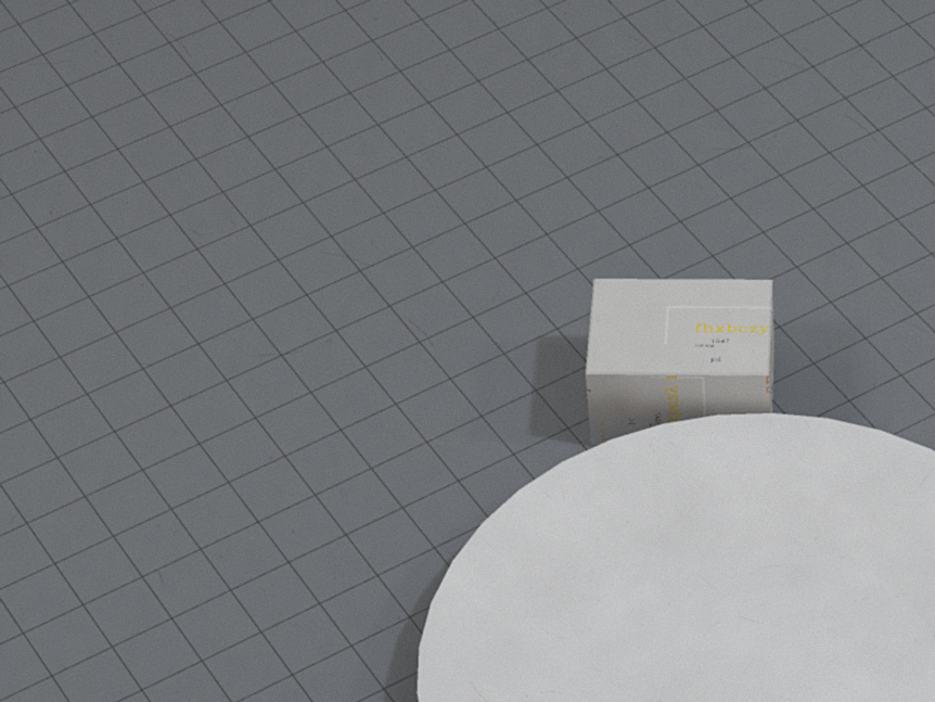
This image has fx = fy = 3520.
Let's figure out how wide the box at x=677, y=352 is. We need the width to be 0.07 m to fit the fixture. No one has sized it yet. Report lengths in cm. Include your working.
Distance from the camera ≈ 142.7 cm
Edge pixels: (587, 361), (772, 361)
Size in the image = 772 - 587 = 185 px
Physical size = distance from the camera · size in the image / focal length = 142.7 · 185 / 3520 = 7.5 cm
